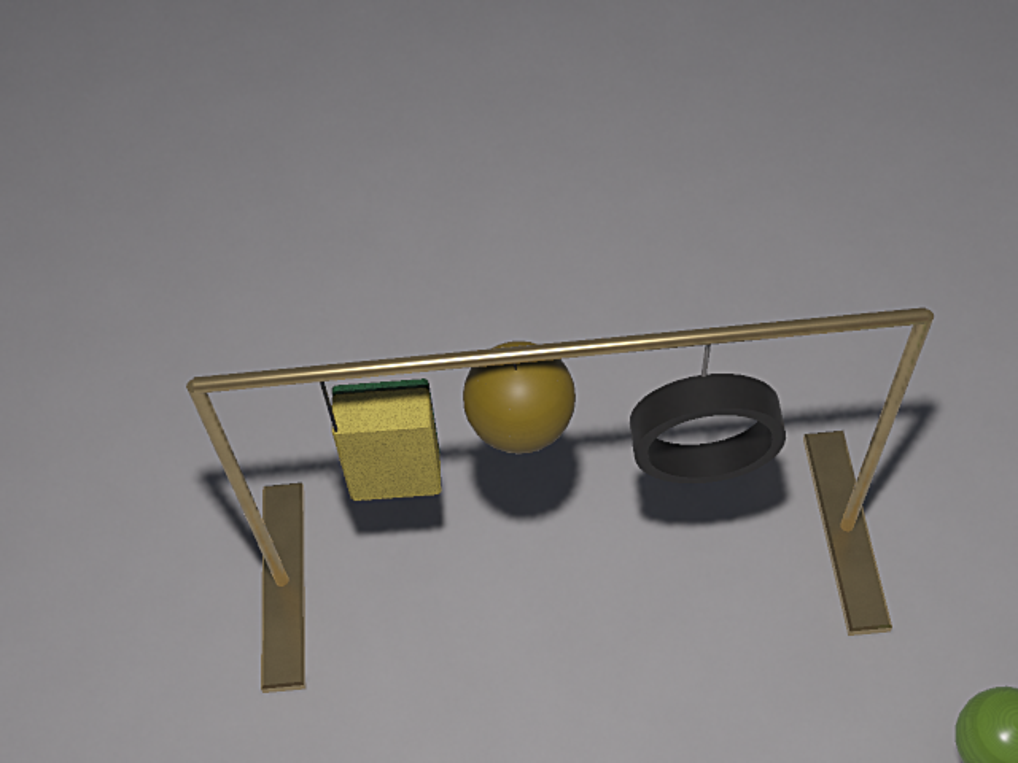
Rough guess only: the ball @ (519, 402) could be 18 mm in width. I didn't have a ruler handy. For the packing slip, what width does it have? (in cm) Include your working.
Depth: about 80.2 cm
Opposite edges: (466, 413), (575, 402)
Size in pixels = sqrt((575 - 466)^2 + (413 - 402)^2) = 110 px
Focal length: about 1380 px
True size = depth * size in pixels / focal length = 80.2 * 110 / 1380 = 6.4 cm
